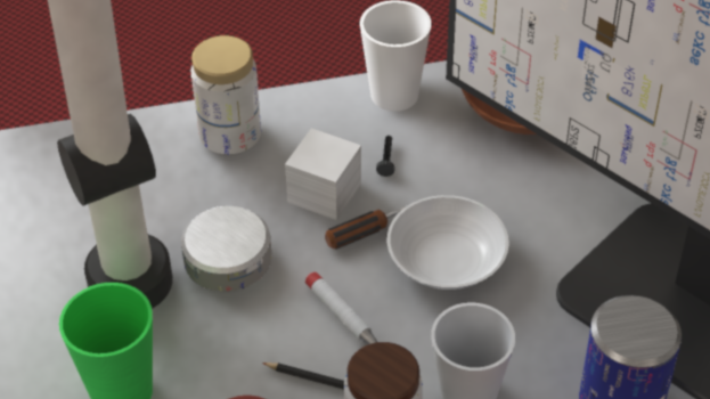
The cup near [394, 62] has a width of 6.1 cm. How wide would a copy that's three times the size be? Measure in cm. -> 18.3
